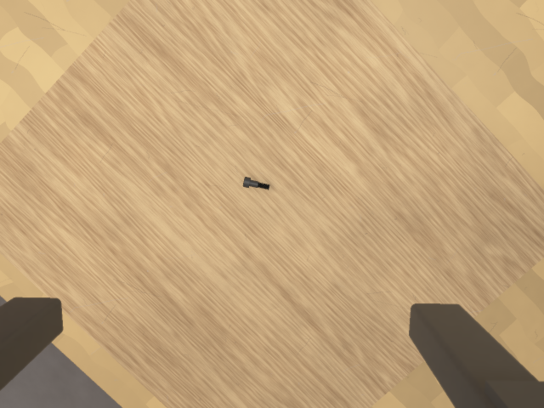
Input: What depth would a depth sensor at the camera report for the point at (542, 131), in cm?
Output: 38.2cm
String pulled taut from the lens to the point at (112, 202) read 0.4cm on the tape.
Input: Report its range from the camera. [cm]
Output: 0.4cm can't be right. It looks like about 39.8cm.
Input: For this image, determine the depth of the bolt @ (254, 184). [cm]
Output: 38.5cm
